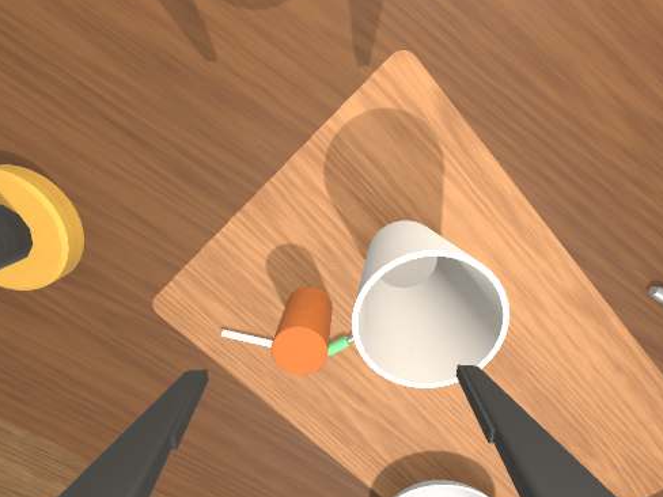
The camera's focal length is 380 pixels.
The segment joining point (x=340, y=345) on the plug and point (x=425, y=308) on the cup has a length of 8.1 centimeters.
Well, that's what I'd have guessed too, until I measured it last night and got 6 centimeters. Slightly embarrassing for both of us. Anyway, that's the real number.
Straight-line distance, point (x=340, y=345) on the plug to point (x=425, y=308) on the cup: 6 centimeters.
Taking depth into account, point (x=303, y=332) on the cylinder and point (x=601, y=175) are 16.8 centimeters apart.
